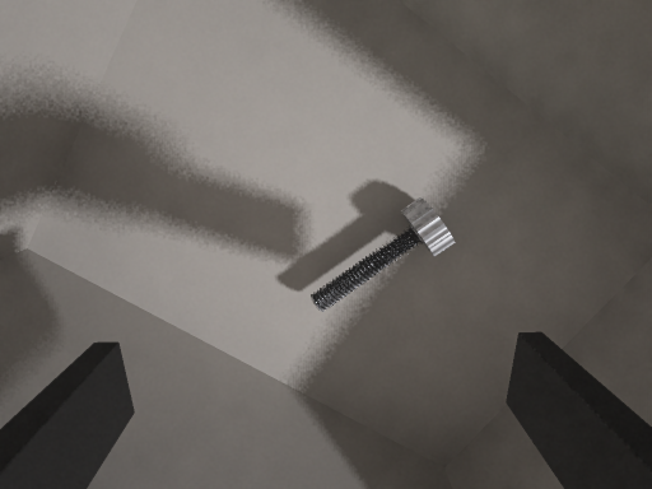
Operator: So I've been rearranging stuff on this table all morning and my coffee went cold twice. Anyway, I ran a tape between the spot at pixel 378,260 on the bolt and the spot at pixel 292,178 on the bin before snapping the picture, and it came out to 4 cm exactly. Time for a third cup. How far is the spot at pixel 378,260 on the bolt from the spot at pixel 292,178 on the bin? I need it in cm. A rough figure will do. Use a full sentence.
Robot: Measured point to point, the spot at pixel 378,260 on the bolt and the spot at pixel 292,178 on the bin are 4 cm apart.
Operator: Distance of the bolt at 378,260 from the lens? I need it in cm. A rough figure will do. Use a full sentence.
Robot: The depth of the bolt at 378,260 is 12 cm.
